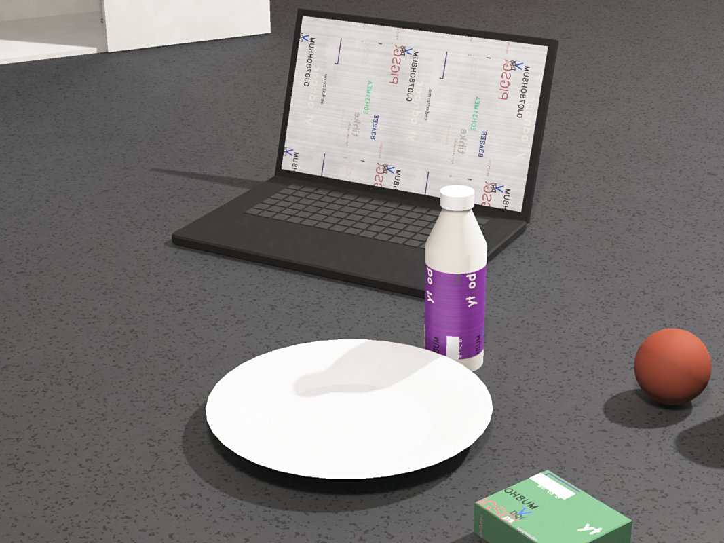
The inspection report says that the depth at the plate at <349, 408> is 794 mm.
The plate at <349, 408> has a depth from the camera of 794 mm.
